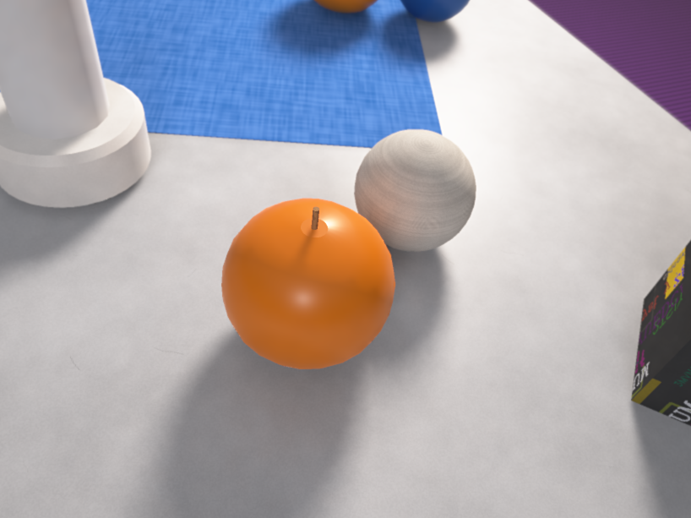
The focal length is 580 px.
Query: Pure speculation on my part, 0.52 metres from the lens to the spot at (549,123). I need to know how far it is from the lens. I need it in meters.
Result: 0.418
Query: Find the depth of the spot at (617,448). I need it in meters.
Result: 0.255
